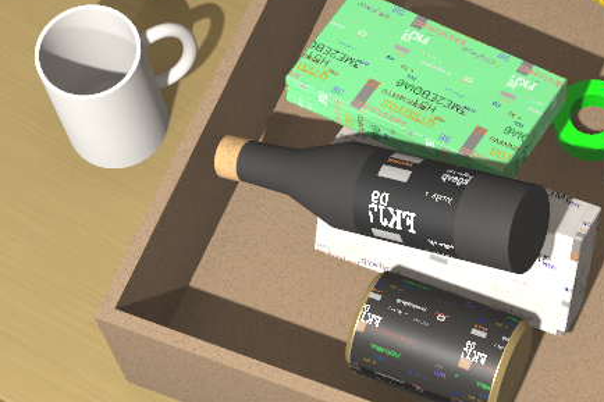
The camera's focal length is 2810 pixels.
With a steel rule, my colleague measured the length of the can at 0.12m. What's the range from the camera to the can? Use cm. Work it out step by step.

Real size ~ 12.0 cm (from the question)
Opposite edges: (355, 316), (522, 375)
Size in the image = sqrt((522 - 355)**2 + (375 - 316)**2) = 177 px
Depth = focal length * real size / size in the image = 2810 * 12.0 / 177 = 190.5 cm
